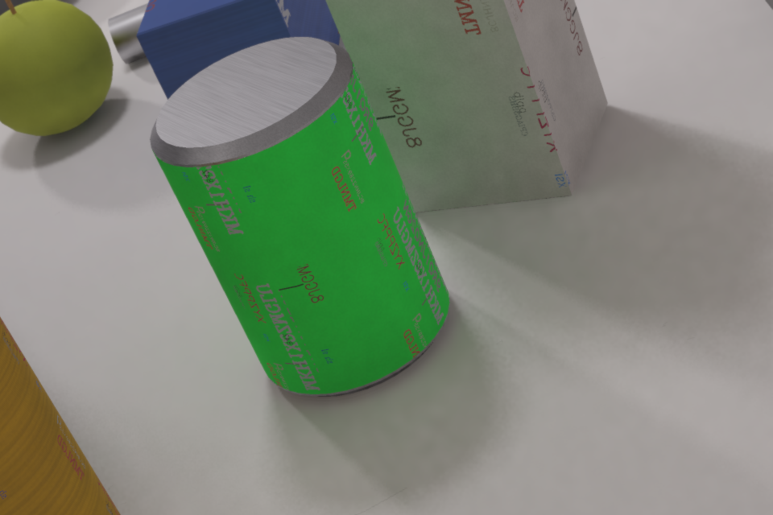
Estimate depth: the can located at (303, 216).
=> Close to 528 mm.
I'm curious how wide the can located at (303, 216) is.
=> Roughly 72 mm.
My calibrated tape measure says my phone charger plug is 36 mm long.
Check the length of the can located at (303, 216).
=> close to 126 mm
